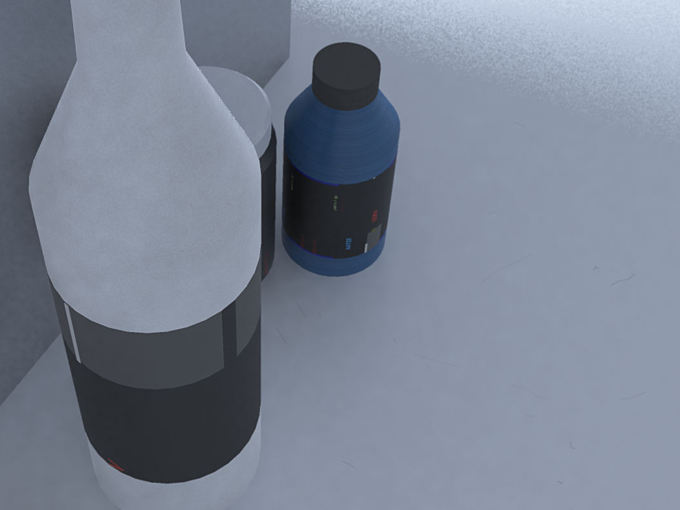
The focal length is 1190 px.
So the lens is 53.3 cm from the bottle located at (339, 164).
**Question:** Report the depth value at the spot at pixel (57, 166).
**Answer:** 36 cm

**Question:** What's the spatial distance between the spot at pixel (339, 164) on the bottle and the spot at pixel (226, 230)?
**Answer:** 16.7 cm

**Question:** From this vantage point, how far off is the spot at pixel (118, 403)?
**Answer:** 43.5 cm

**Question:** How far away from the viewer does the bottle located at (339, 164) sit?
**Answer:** 53.3 cm

